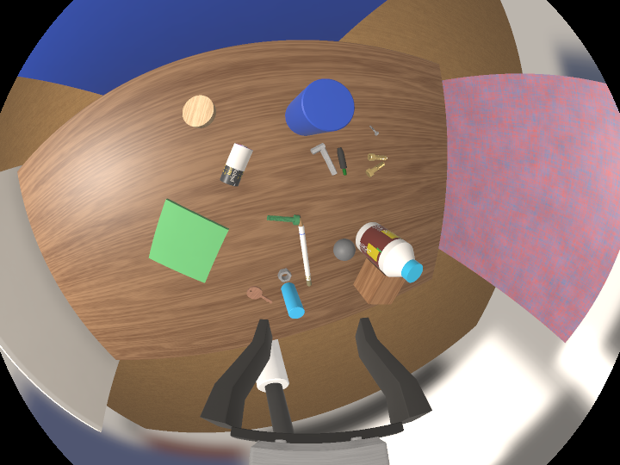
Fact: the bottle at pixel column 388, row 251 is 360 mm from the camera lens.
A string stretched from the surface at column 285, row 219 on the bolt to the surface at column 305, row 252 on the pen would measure 88 mm.
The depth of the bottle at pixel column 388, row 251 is 360 mm.
